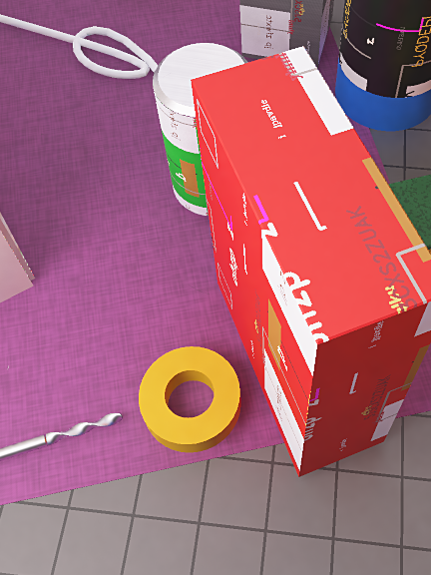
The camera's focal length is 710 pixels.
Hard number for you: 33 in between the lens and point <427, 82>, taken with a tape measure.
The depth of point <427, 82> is 33 in.
